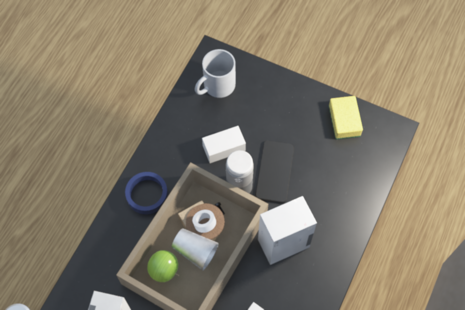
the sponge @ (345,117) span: 0.1 meters
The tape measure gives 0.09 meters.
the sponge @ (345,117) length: 0.09 meters
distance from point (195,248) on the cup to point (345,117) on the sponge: 0.44 meters
